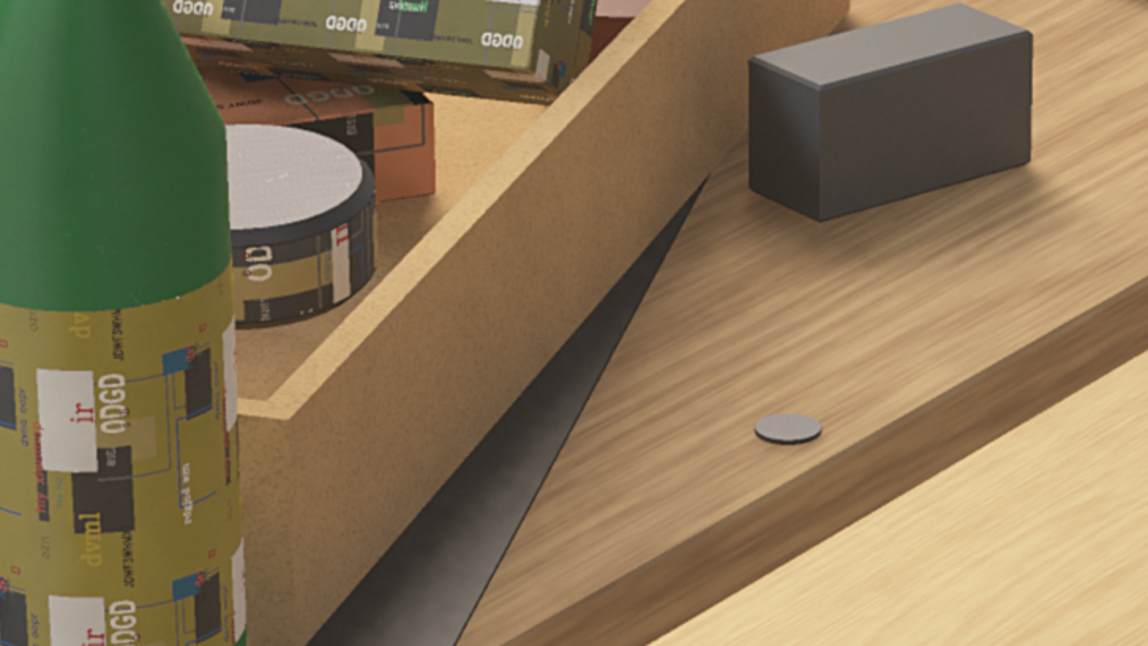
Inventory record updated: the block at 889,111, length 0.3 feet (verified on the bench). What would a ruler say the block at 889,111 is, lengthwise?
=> 0.3 feet
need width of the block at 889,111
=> 0.2 feet
